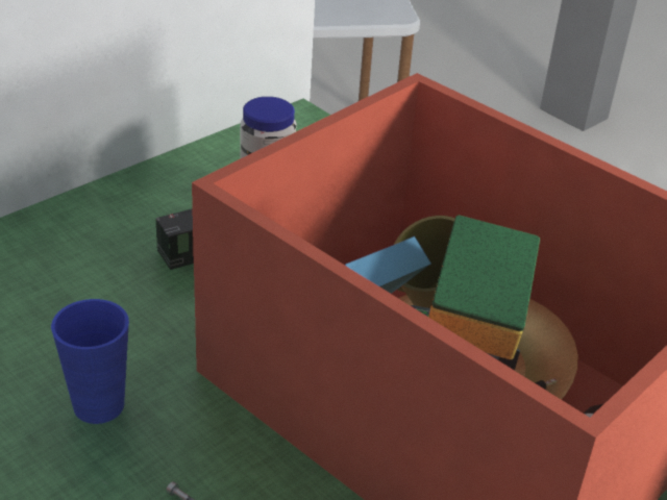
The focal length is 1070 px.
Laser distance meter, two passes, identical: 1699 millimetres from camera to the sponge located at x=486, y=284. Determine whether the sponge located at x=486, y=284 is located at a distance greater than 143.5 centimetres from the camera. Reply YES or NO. YES
